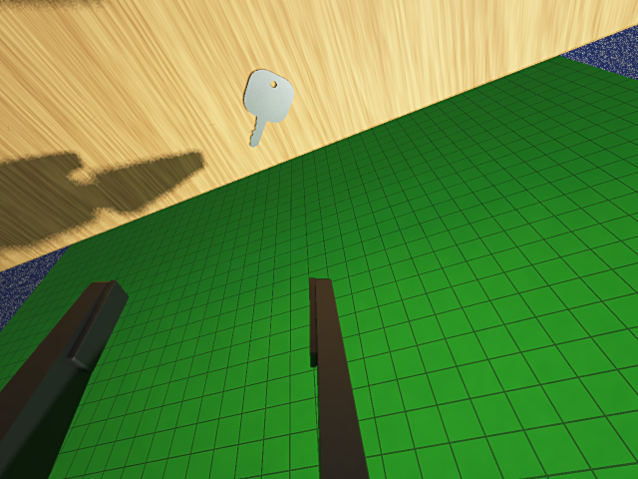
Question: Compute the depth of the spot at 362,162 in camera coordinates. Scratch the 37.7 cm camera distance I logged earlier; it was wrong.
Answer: The camera is 38 cm from the spot at 362,162.

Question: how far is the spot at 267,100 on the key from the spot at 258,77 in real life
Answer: About 1.4 cm apart.

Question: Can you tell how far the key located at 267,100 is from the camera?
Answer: The depth is 18.7 cm.

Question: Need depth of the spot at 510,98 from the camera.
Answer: 36 cm from the camera.

